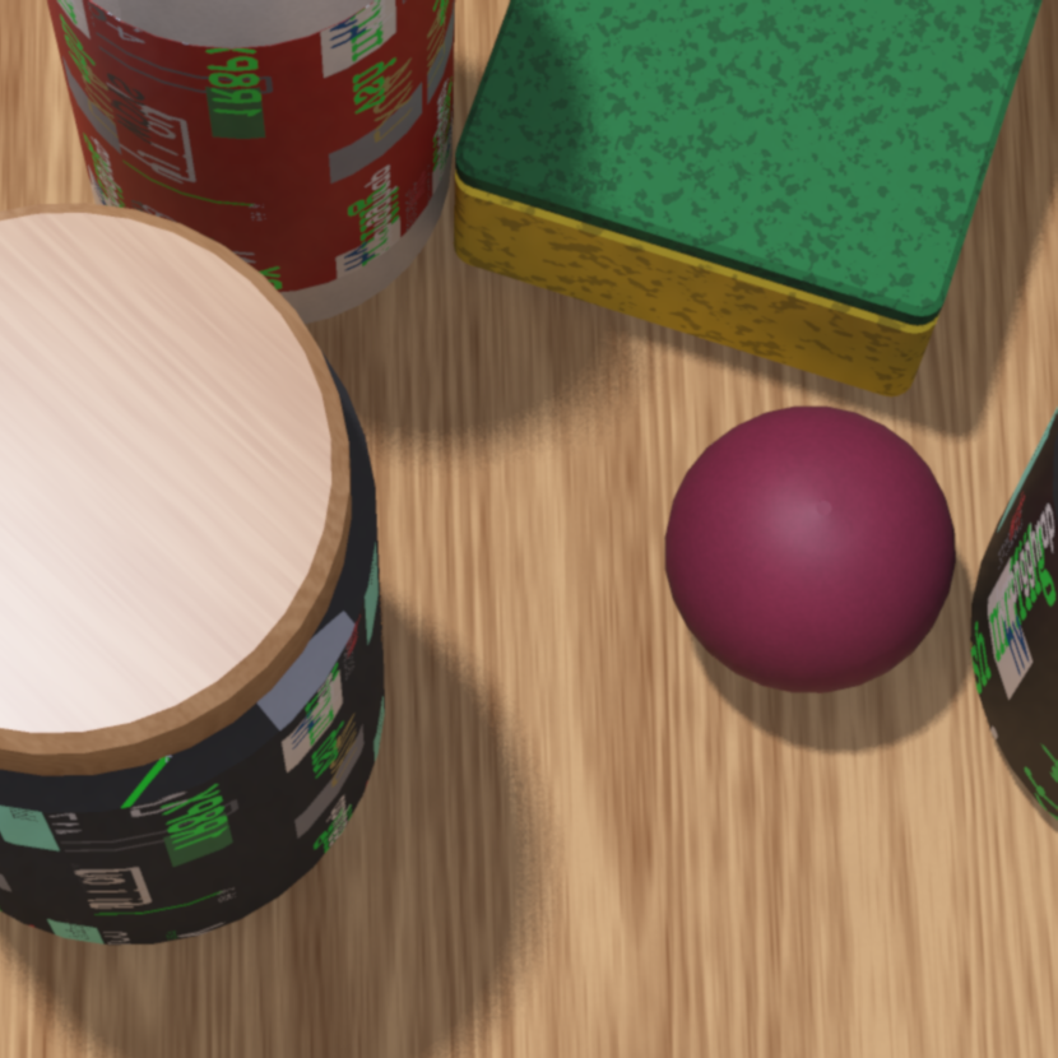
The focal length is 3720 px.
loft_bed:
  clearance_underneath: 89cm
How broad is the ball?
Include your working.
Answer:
Depth ≈ 50.6 cm
Edge pixels: (664, 549), (955, 549)
Size in pixels = 955 − 664 = 291 px
Actual size = depth × size in pixels / focal length = 50.6 × 291 / 3720 = 4.0 cm
